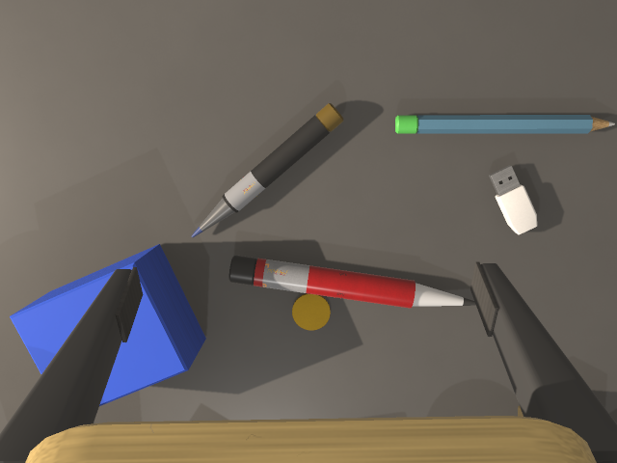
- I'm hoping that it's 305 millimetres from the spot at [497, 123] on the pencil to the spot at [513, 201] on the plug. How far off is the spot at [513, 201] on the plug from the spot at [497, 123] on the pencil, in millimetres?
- 42 millimetres
